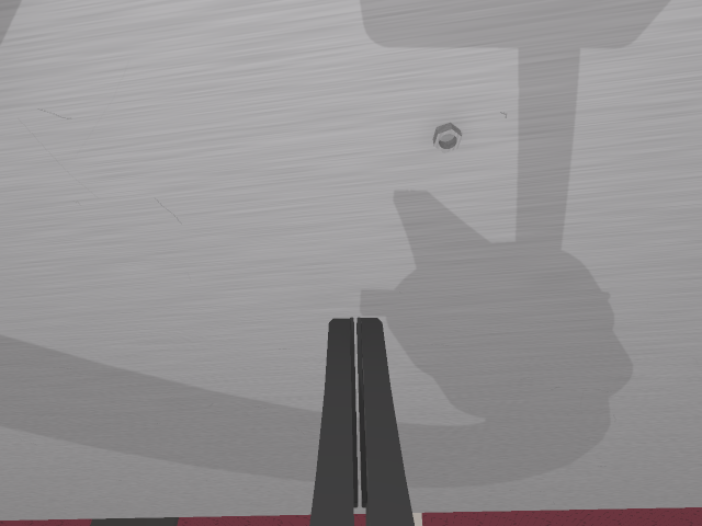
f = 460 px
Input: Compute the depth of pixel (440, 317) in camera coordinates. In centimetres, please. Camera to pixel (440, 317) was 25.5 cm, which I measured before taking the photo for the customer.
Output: 25.5 cm
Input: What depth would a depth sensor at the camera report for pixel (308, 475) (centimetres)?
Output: 47.3 cm
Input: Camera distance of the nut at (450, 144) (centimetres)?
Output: 16.8 cm
